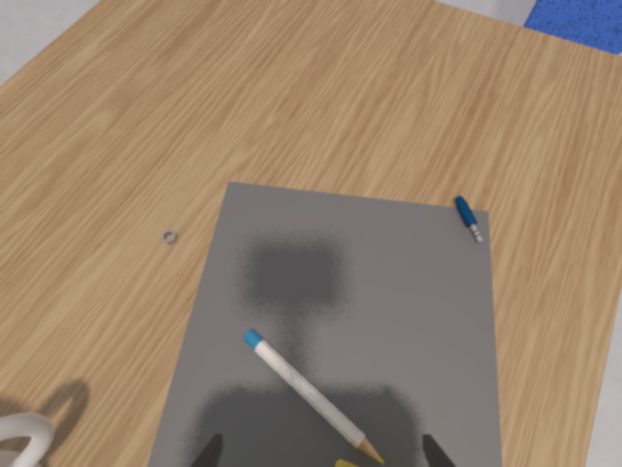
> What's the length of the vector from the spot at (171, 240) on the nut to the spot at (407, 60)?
268 millimetres.
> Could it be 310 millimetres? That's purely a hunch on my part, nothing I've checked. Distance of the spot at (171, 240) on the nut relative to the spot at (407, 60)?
268 millimetres.
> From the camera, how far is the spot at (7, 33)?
1823 millimetres.
